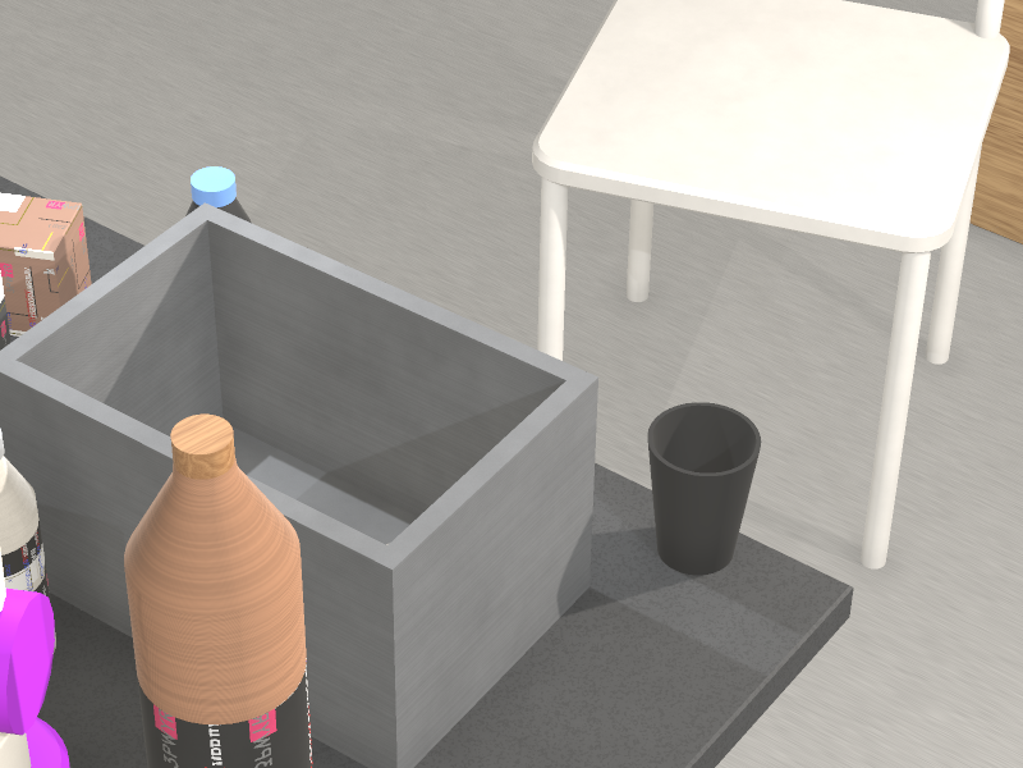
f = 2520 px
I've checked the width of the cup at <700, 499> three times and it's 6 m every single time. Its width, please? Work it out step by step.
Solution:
6 m can't be right, so I'll go by the picture.
Distance ~ 154.8 cm
Endpoints: (652, 488), (749, 488)
Span in pixels = 749 - 652 = 97 px
Real span = distance * span in pixels / focal length = 154.8 * 97 / 2520 = 6.0 cm
